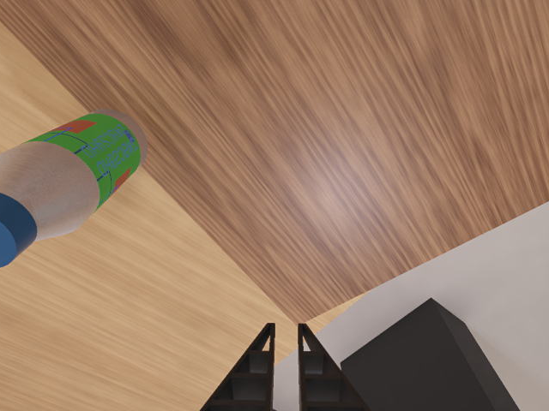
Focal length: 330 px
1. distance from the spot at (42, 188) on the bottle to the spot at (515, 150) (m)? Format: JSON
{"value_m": 0.3}
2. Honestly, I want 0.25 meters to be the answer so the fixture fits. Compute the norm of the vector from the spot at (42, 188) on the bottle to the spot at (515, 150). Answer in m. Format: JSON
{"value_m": 0.3}
